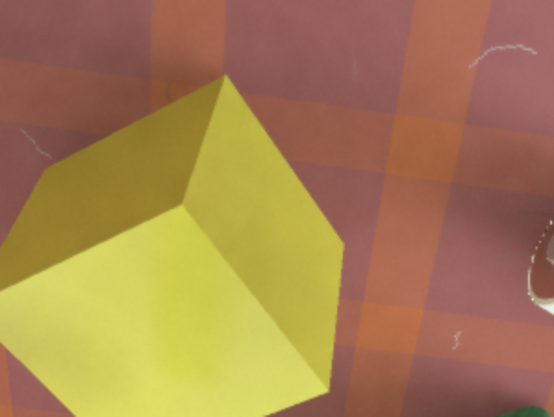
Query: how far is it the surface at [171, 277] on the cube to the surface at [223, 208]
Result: 10 mm
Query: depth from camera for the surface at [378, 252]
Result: 149 mm
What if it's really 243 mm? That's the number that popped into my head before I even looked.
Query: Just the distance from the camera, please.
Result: 149 mm
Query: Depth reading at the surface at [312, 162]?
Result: 142 mm
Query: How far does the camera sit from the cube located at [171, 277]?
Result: 116 mm
